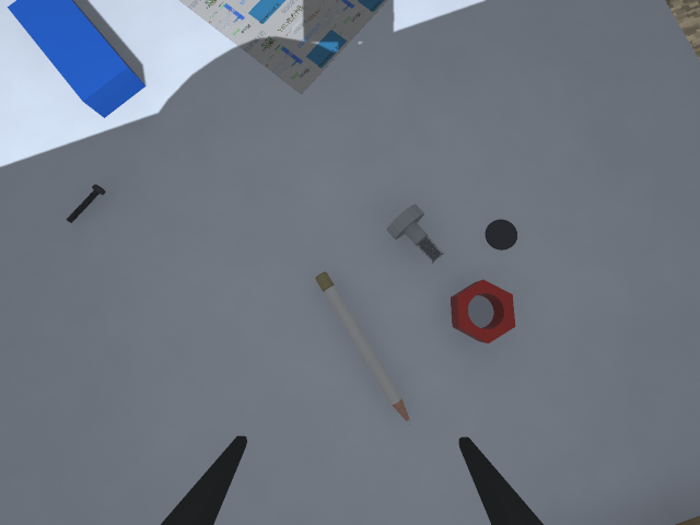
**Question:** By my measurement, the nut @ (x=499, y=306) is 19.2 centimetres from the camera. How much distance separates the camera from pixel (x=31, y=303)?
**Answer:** 21.3 centimetres

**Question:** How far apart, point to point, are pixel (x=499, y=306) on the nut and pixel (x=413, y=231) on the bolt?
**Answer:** 6.1 centimetres

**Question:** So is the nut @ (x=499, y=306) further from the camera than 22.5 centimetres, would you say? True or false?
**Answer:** False

